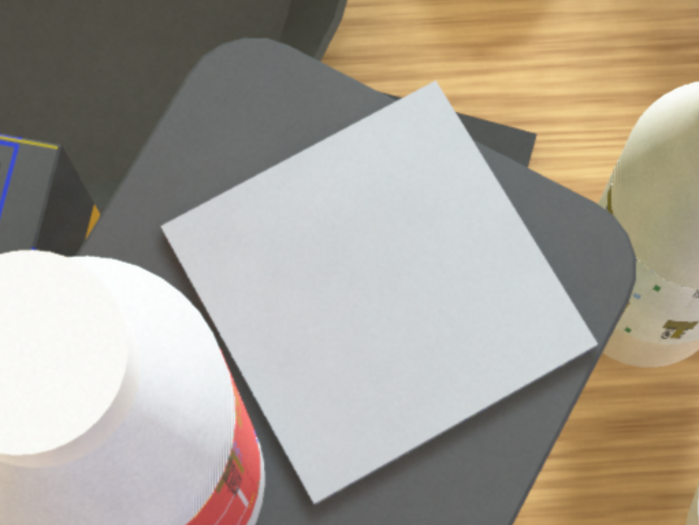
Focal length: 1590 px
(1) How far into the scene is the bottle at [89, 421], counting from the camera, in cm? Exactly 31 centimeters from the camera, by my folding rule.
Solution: 31 centimeters
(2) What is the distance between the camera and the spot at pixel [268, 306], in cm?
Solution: 50.6 centimeters
